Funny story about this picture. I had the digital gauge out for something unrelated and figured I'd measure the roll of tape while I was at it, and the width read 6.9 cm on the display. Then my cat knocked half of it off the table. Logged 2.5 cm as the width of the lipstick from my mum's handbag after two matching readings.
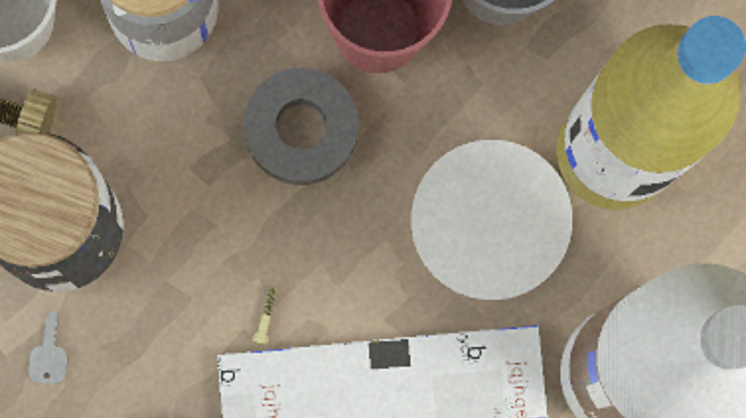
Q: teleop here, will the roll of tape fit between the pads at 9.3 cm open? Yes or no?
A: Yes
